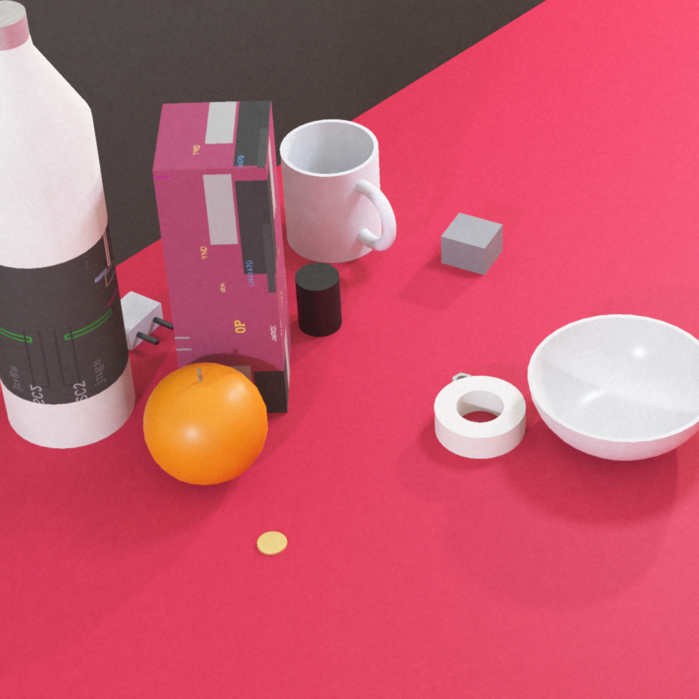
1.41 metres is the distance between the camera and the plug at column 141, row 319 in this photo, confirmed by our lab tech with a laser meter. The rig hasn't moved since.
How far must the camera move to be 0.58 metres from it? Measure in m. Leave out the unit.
0.83
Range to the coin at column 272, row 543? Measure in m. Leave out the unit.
1.26
